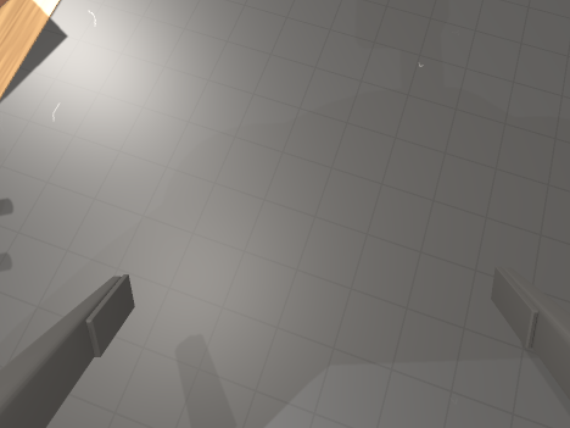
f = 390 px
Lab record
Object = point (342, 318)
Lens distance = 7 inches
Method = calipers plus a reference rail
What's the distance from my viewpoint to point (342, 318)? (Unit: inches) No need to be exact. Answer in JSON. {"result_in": 7}
